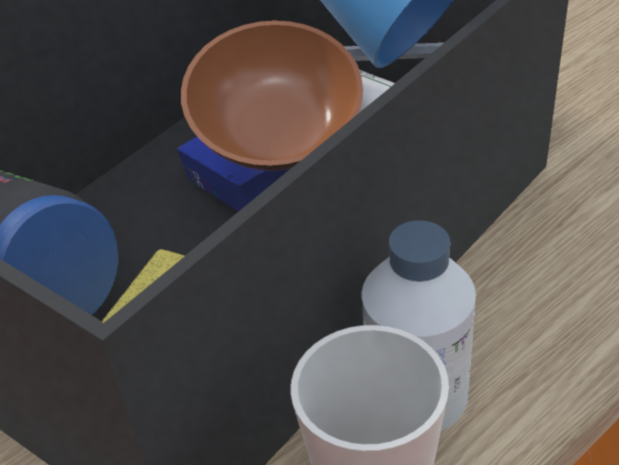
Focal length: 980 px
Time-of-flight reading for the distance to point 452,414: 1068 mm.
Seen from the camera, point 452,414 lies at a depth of 1068 mm.
